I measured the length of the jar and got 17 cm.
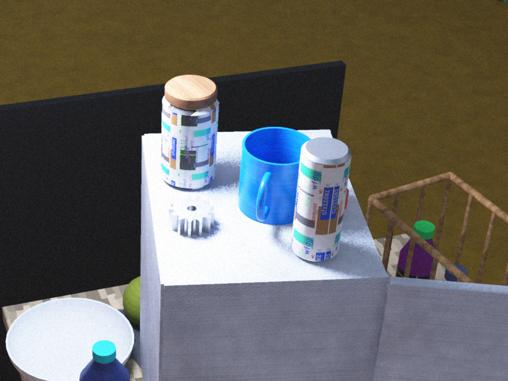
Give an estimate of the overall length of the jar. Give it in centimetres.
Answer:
17
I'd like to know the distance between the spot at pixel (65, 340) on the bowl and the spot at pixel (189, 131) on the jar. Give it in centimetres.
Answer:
63
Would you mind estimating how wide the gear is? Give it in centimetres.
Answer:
6
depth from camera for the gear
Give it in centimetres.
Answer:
157
